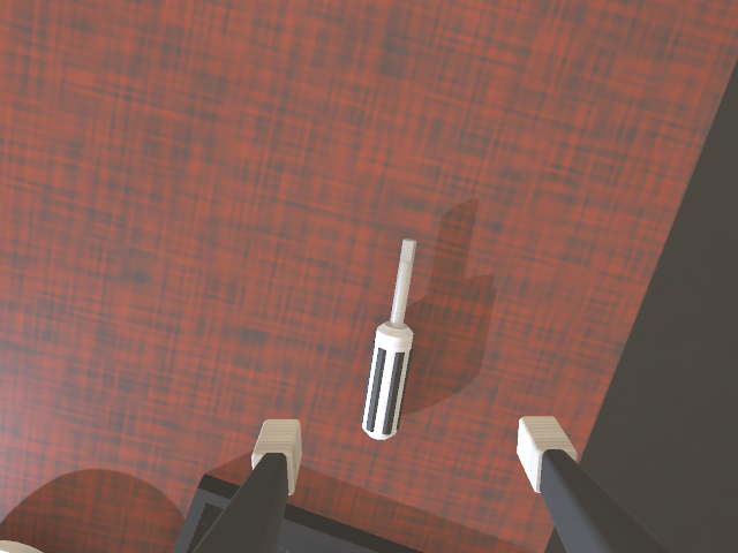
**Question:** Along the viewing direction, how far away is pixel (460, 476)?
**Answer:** 10.8 in

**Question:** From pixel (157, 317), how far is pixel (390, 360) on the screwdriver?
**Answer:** 4.5 in

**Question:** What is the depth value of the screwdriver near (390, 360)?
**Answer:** 9.4 in

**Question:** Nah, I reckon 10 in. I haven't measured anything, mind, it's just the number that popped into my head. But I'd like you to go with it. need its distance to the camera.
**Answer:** 9.4 in

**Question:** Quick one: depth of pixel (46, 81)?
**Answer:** 9 in

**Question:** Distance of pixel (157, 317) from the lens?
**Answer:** 10 in

